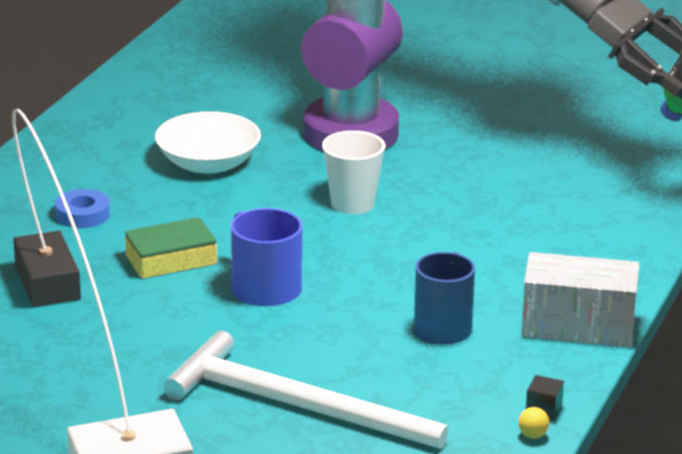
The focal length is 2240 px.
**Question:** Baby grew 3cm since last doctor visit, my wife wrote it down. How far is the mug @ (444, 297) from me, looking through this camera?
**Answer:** Approximately 251cm

